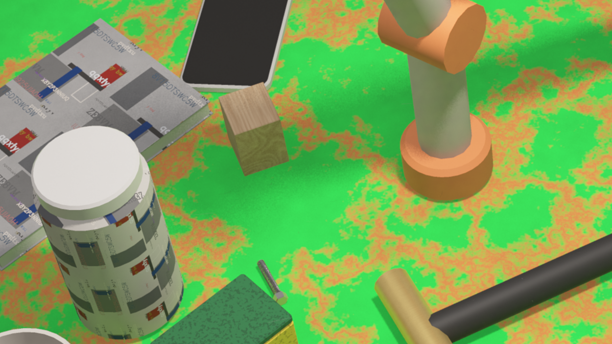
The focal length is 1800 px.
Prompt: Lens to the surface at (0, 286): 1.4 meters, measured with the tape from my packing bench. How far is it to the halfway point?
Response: 0.7 meters

